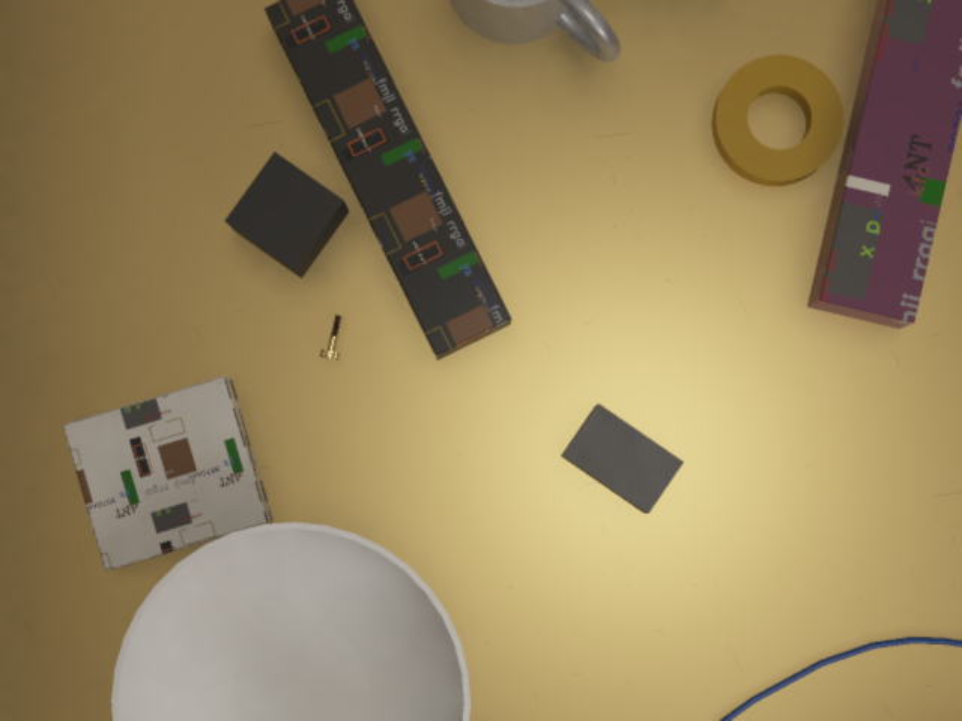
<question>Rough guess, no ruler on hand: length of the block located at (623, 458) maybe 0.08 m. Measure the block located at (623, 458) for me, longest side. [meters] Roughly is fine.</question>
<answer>0.05 m.</answer>
